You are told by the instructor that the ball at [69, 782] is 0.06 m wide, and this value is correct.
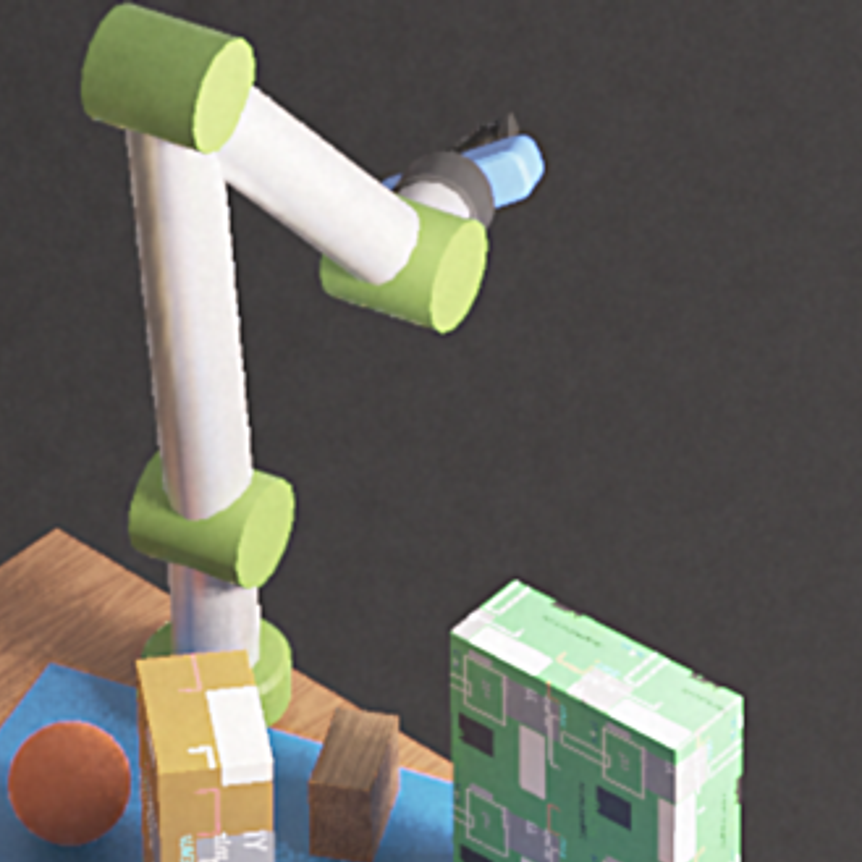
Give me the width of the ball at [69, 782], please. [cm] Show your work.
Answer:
Real span ≈ 6.0 cm, as given
Answer: 6.0 cm
